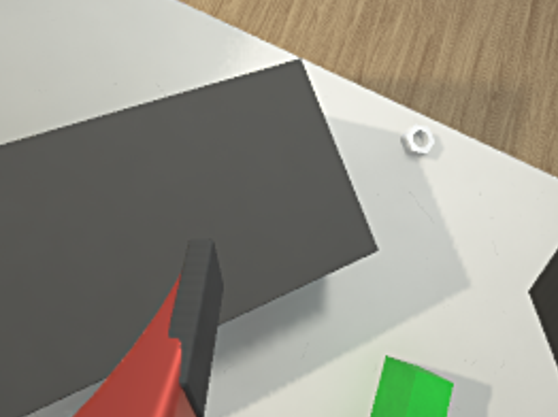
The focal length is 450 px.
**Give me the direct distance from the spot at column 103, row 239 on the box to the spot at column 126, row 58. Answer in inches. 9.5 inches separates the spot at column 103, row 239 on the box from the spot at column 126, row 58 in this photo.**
9.5

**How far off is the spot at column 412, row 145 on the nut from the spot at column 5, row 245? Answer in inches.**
16.9

